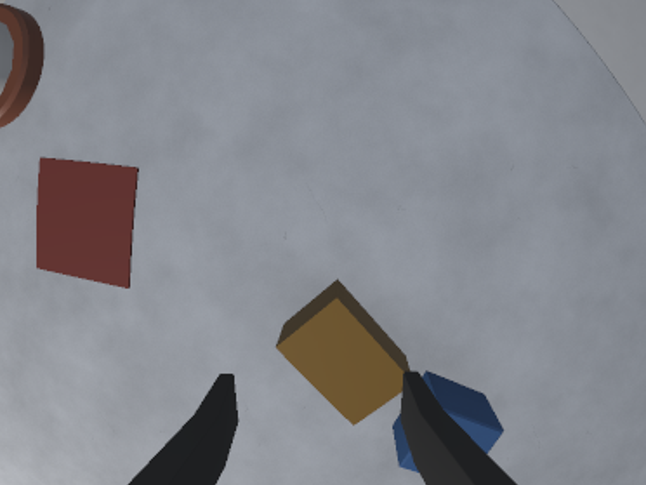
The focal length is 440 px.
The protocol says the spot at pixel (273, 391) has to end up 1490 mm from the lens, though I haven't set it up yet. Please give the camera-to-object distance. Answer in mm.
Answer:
272 mm
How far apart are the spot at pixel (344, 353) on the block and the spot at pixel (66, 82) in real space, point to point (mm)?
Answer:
242 mm
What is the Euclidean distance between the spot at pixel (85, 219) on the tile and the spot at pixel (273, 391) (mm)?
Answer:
166 mm
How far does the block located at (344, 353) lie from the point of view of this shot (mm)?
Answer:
226 mm
